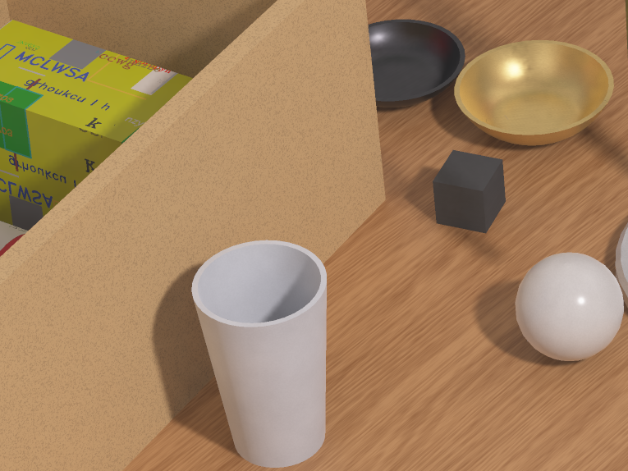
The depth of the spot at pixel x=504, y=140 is 1.93 meters.
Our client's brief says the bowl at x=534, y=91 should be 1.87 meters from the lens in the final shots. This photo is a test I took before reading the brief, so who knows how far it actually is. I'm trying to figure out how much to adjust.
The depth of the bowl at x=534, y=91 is 1.97 meters.
